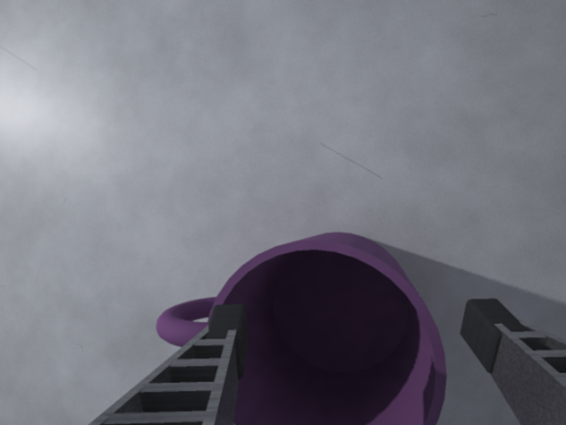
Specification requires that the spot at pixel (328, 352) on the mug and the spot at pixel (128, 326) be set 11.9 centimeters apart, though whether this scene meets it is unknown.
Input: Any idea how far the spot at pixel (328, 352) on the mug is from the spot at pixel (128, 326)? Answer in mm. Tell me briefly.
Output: roughly 127 mm
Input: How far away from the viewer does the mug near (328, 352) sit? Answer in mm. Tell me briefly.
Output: Depth: 181 mm.
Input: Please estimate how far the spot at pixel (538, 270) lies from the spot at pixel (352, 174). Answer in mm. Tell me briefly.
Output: About 100 mm apart.
